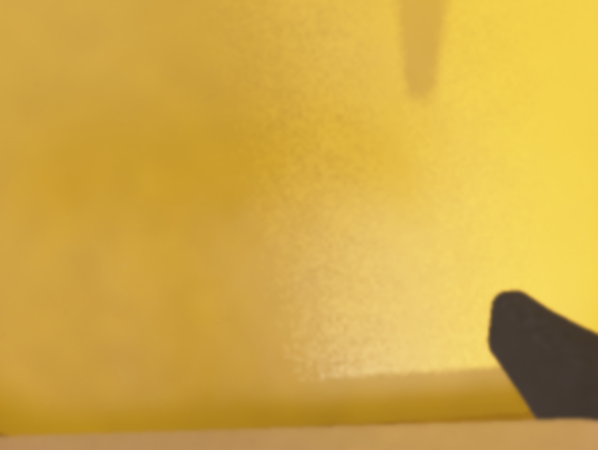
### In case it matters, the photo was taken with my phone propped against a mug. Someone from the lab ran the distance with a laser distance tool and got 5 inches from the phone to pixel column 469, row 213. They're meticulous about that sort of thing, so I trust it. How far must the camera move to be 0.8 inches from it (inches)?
Going by the figure you gave, it's 4.2 inches.

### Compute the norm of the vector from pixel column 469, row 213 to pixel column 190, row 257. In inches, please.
It comes to 2.2 inches.

